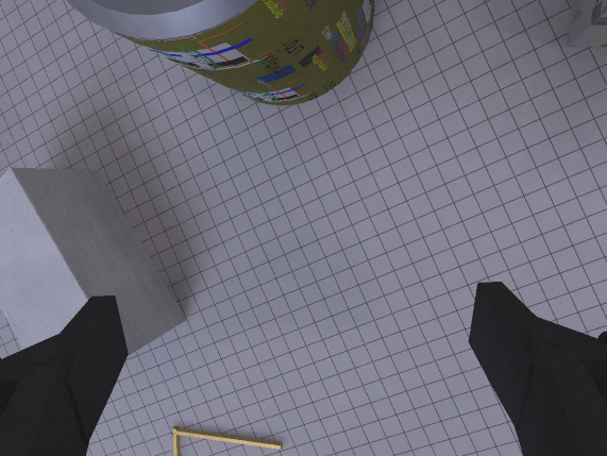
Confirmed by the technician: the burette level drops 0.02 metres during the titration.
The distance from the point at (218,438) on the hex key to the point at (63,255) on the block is 0.113 metres.
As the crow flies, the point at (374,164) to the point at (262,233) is 0.058 metres.
